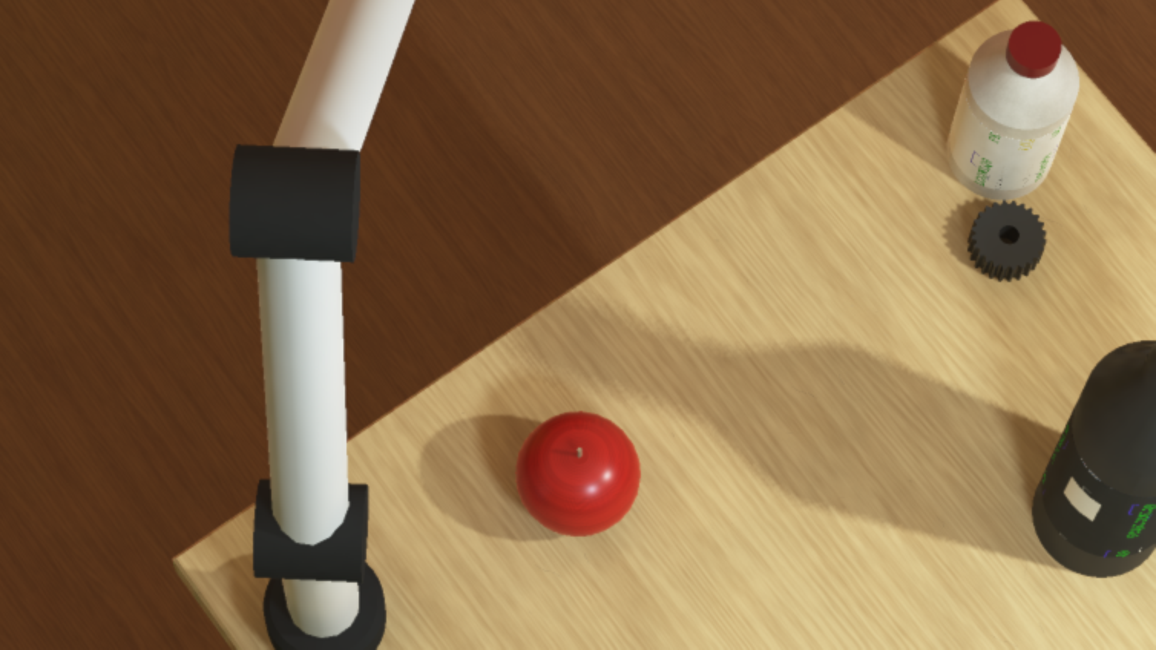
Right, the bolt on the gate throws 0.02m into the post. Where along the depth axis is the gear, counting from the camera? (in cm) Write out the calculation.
Actual size: about 4.4 cm
Opposite edges: (971, 229), (1042, 253)
Size in pixels = sqrt((1042 - 971)^2 + (253 - 229)^2) = 75 px
Focal length: about 3440 px
Depth = focal length * actual size / size in pixels = 3440 * 4.4 / 75 = 201.8 cm
